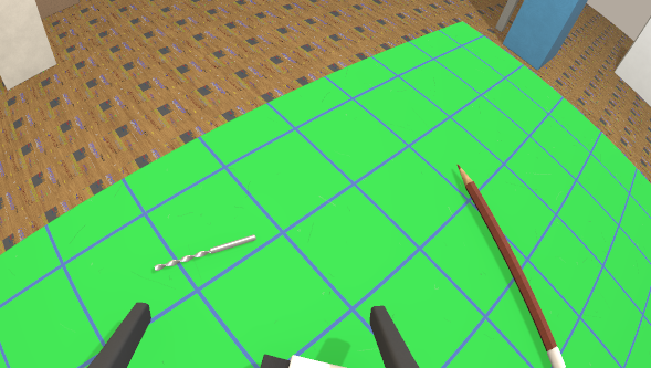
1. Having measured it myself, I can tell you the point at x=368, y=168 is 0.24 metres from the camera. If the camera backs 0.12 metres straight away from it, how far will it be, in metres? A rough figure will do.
0.36 metres
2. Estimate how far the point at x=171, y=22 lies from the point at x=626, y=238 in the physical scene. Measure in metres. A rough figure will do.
1.78 metres
